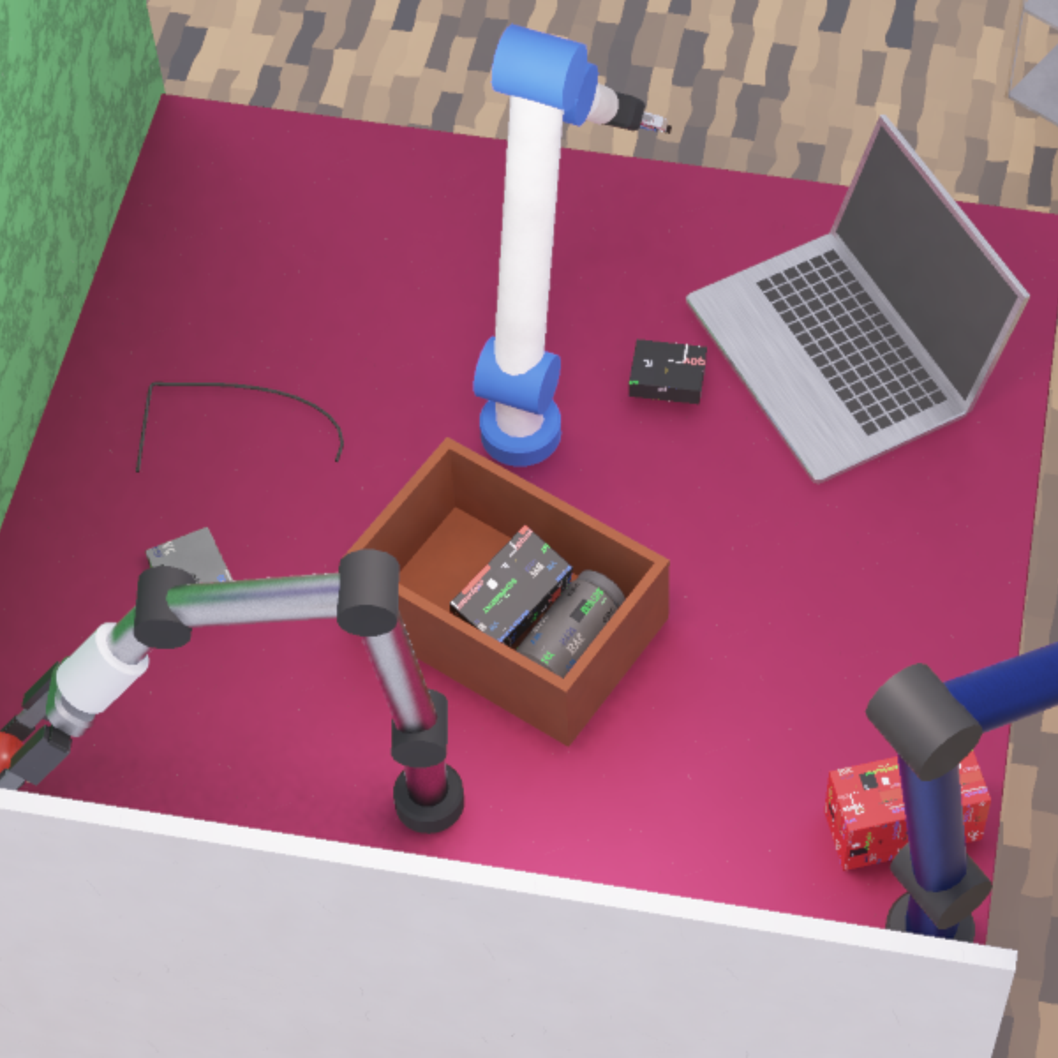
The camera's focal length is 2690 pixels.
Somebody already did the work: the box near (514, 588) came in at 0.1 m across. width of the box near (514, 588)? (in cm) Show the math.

Real size = 10.0 cm (as stated)
So the width is 10.0 cm.
